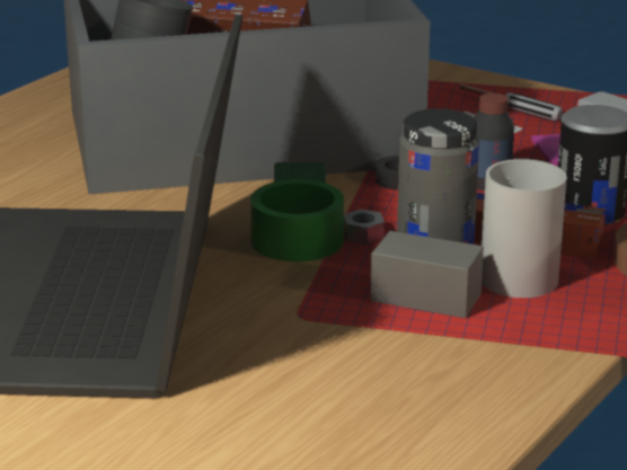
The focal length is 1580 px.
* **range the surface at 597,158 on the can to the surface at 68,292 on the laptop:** 2 ft.
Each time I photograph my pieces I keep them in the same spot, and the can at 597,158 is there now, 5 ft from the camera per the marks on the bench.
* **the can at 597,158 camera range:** 5 ft.
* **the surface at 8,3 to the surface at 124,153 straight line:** 11 ft.
